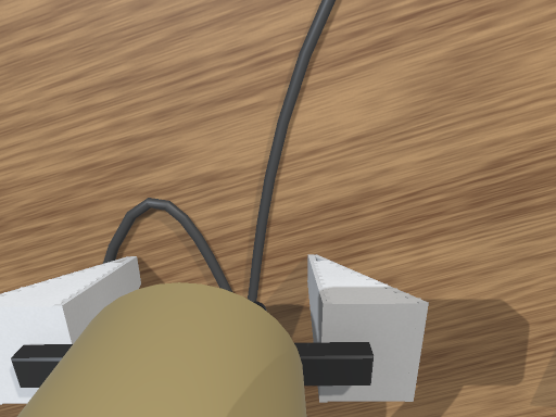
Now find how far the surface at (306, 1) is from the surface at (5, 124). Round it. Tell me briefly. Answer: Somewhere around 11 cm.
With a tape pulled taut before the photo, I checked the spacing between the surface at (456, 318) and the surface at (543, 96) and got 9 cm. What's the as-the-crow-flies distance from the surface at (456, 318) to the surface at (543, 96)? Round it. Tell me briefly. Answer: I'll go with the given 9 cm.
